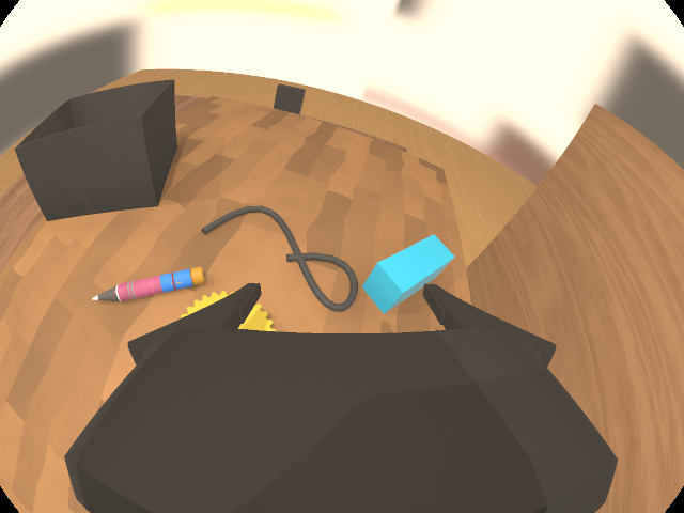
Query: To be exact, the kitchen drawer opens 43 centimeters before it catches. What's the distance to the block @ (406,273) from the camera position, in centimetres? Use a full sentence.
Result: Seen from the camera, the block @ (406,273) lies at a depth of 17.1 centimeters.
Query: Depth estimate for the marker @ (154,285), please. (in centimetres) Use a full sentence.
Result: The z-distance from the camera to the marker @ (154,285) is 13.1 centimeters.
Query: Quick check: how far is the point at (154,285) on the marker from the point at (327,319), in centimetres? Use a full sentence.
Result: From the point at (154,285) on the marker to the point at (327,319) it is 11.7 centimeters.
